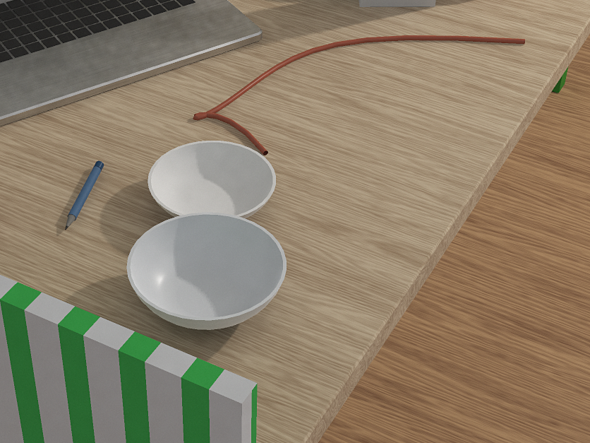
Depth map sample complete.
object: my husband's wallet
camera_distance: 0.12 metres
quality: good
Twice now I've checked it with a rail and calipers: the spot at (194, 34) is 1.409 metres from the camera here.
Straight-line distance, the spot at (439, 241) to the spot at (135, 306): 0.289 metres.
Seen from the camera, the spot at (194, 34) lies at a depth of 1.409 metres.
